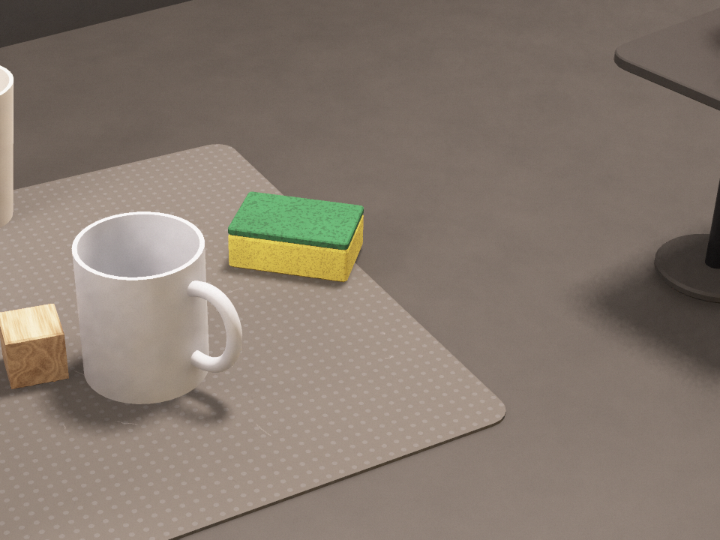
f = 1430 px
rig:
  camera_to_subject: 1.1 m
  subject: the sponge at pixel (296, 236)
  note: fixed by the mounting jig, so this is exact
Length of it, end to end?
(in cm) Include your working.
Depth = 110.0 cm, as given
Opposite edges: (228, 227), (362, 245)
Size in pixels = √((362 - 228)² + (245 - 227)²) = 135 px
Actual size = depth · size in pixels / focal length = 110.0 · 135 / 1430 = 10.4 cm
